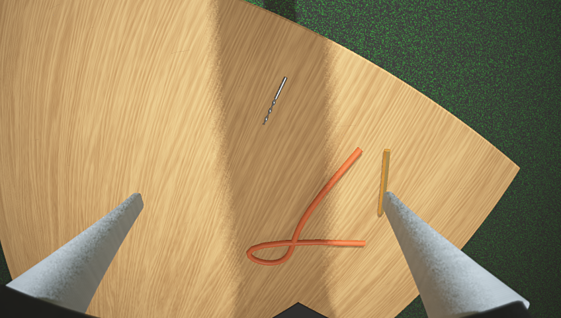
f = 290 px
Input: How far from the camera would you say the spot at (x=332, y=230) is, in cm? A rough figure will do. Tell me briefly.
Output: The z-distance from the camera to the spot at (x=332, y=230) is 32 cm.
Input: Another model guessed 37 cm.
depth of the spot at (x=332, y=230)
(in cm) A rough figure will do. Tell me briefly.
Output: The z-distance from the camera to the spot at (x=332, y=230) is 32 cm.
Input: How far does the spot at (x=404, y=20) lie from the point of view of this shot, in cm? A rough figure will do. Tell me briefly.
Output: The spot at (x=404, y=20) has a depth from the camera of 92 cm.
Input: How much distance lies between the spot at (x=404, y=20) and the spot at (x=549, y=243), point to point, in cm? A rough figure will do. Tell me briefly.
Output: As the crow flies, the spot at (x=404, y=20) to the spot at (x=549, y=243) is 198 cm.
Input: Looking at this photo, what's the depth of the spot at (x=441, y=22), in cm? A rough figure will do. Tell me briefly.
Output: The camera is separated from the spot at (x=441, y=22) by 91 cm.
